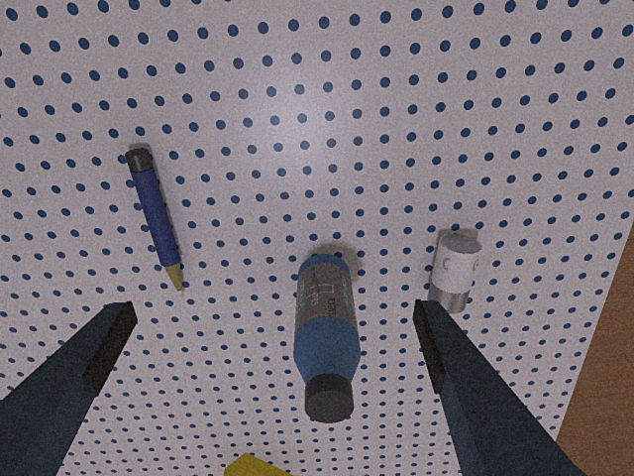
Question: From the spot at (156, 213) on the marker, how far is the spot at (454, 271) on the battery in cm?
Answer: 23.9cm

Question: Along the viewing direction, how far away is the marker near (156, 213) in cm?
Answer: 31.1cm

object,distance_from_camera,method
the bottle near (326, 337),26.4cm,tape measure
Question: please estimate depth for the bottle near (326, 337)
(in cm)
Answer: 26.4cm

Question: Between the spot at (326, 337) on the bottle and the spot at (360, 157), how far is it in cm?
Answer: 13.7cm

